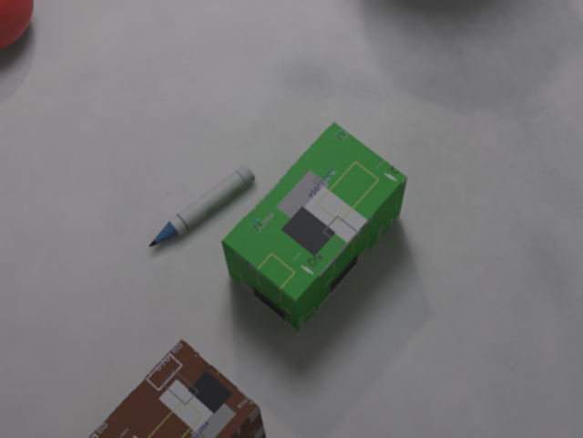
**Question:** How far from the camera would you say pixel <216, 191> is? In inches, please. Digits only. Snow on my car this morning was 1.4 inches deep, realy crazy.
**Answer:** 32.6

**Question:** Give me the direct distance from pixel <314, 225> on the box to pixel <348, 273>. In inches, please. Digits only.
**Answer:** 3.1

